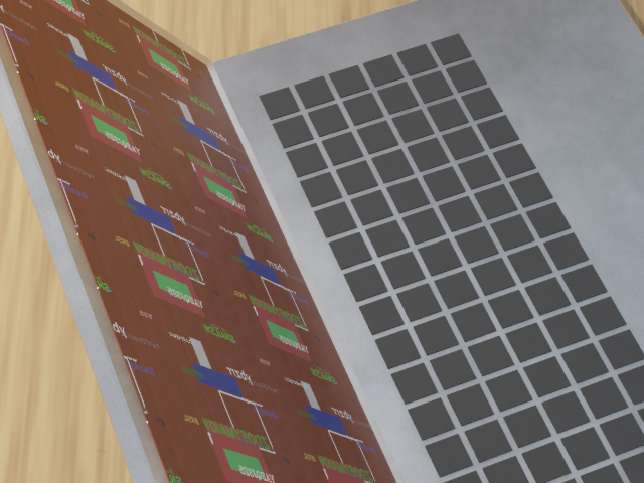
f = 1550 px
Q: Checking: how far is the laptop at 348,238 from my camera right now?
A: 73.7 centimeters.
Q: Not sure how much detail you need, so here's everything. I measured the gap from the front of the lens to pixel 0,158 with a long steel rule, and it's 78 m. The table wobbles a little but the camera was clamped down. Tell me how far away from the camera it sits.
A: About 77.8 centimeters, going by the photo. Is 78 m a typo?
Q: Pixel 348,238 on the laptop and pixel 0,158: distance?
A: 18.4 centimeters.
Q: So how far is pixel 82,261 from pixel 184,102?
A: 19.9 centimeters.
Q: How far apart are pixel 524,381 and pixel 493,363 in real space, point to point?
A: 1.6 centimeters.
